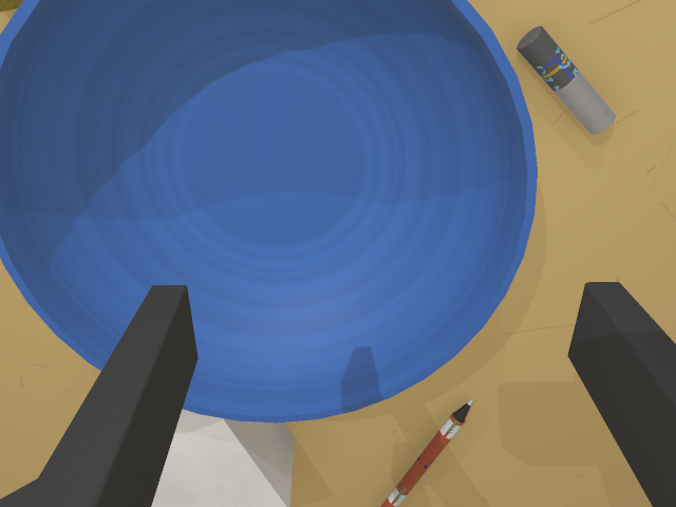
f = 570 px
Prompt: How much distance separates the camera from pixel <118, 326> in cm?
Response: Estimated at 21.3 cm.

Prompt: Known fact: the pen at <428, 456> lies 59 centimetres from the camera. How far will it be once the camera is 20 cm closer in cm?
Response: That comes to 39 cm.

